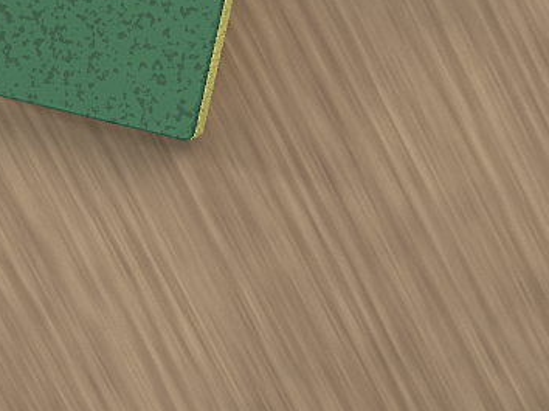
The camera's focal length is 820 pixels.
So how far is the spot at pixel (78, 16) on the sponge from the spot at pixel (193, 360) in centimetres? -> 15.2 cm
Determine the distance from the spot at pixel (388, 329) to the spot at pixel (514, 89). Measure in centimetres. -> 11.2 cm
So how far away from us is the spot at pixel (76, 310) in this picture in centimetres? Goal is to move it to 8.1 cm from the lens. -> 35.8 cm
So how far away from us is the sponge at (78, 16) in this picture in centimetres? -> 31.3 cm
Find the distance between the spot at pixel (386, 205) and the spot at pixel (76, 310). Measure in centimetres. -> 14.2 cm
